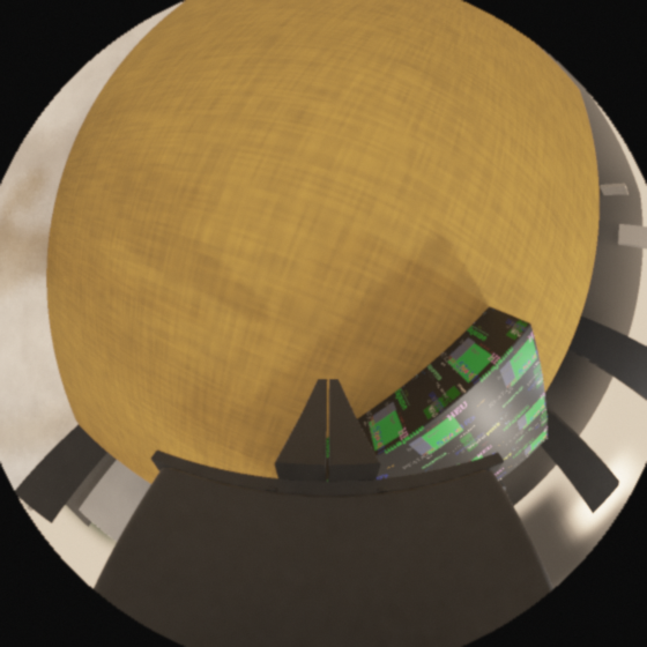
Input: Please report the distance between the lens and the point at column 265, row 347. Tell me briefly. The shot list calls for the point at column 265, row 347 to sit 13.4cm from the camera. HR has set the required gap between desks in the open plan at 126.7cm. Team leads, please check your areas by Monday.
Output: Its depth is about 16.4cm.
